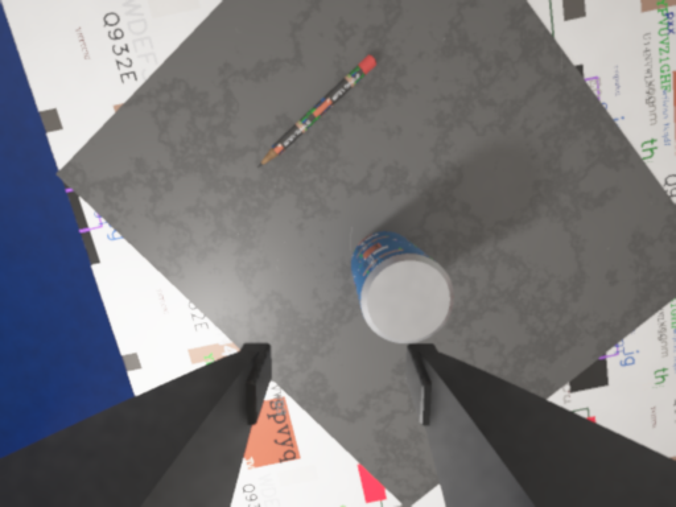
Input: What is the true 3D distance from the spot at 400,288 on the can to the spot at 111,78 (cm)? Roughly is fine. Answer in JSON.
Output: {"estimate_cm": 32}
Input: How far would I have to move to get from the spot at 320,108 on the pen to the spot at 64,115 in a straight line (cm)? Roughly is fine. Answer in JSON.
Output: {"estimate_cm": 23}
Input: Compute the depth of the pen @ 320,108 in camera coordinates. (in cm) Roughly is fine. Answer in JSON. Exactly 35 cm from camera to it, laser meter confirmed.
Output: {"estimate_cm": 35}
